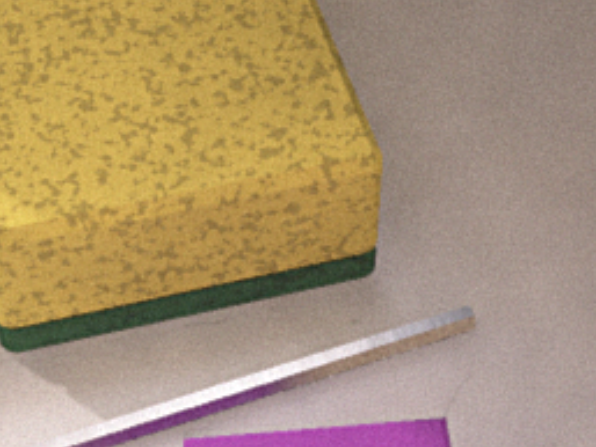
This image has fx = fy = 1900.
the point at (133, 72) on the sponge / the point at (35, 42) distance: 0.7 inches.
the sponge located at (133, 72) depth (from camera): 12.7 inches.
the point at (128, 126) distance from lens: 12.3 inches.
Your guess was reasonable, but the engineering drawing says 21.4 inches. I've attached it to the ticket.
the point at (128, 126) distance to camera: 21.4 inches.
